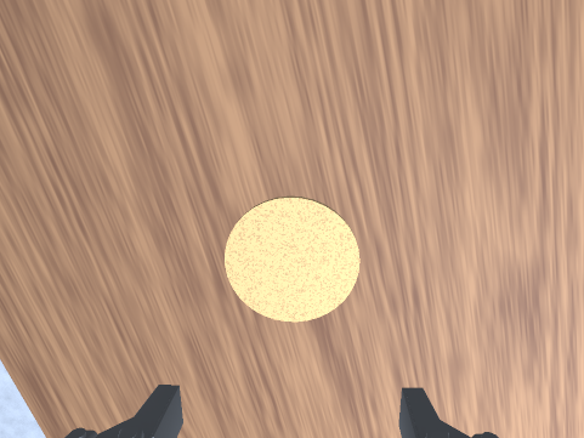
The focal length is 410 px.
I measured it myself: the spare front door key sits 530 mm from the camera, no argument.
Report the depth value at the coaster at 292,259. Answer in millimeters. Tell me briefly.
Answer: 264 mm, roughly.
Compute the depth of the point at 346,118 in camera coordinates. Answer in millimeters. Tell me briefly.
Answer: Close to 239 mm.
